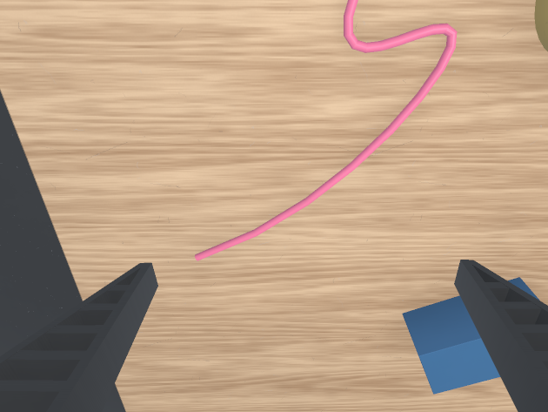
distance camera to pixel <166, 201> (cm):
22.6
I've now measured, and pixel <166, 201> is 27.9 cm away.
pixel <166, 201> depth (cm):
27.9
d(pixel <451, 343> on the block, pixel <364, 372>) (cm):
12.2
